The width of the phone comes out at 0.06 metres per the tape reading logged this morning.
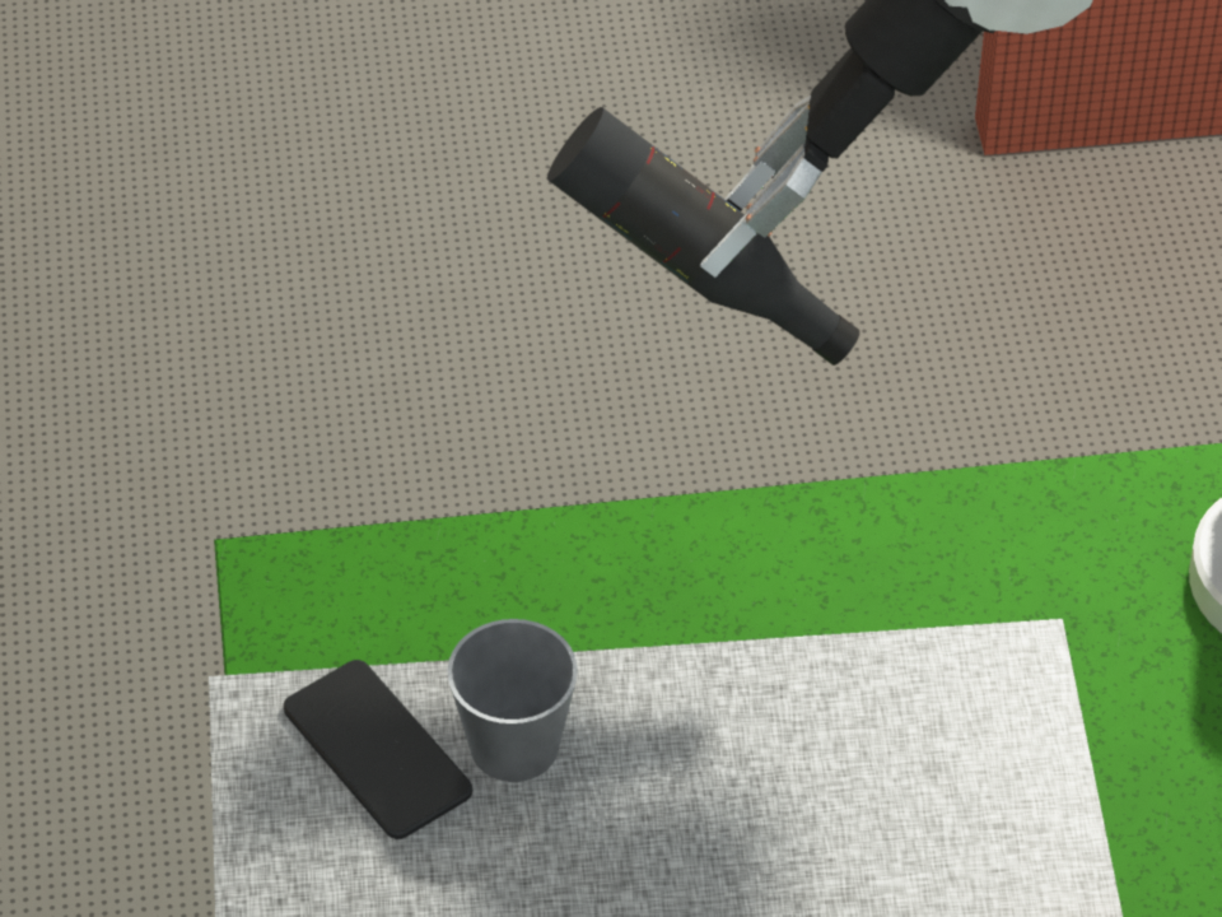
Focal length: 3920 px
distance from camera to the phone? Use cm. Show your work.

Physical span = 6.0 cm, as given
Endpoints: (340, 780), (414, 717)
Span in pixels = sqrt((414 - 340)^2 + (780 - 717)^2) = 97 px
Distance from the camera = focal length * physical span / span in pixels = 3920 * 6.0 / 97 = 242.5 cm
